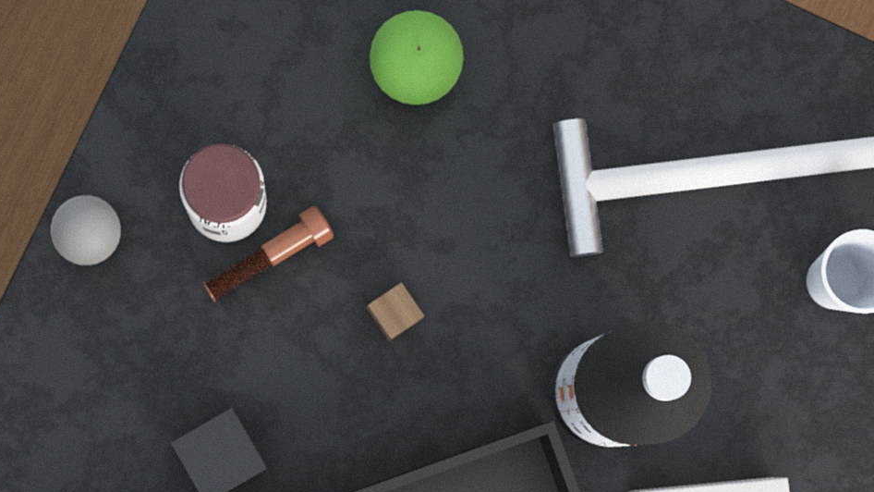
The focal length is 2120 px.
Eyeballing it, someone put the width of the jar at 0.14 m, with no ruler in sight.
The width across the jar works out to 0.06 m.
